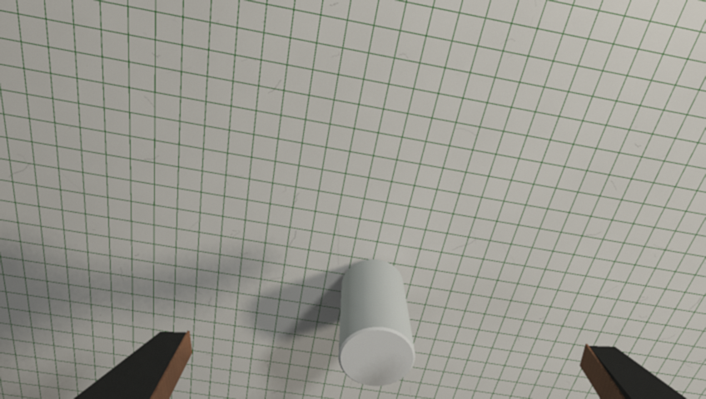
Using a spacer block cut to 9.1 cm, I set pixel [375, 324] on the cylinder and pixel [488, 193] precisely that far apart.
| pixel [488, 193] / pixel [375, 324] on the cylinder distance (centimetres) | 9.1 |
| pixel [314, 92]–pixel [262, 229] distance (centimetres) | 7.9 |
